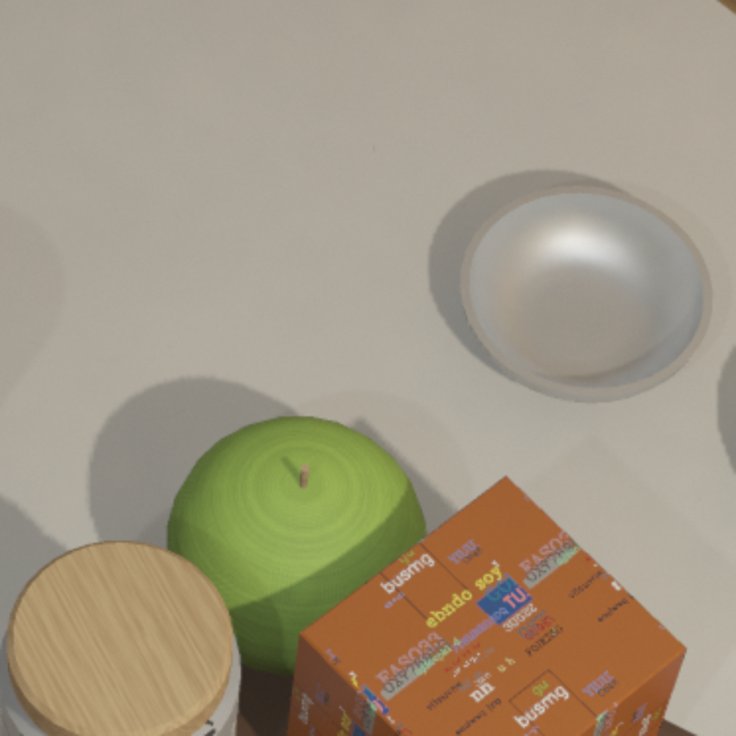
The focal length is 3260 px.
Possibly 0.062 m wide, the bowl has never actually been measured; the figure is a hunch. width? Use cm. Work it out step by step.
Distance from the camera ≈ 109.2 cm
Endpoints: (462, 294), (711, 294)
Size in pixels = 711 − 462 = 249 px
Physical size = distance from the camera × size in pixels ÷ focal length = 109.2 × 249 ÷ 3260 = 8.3 cm
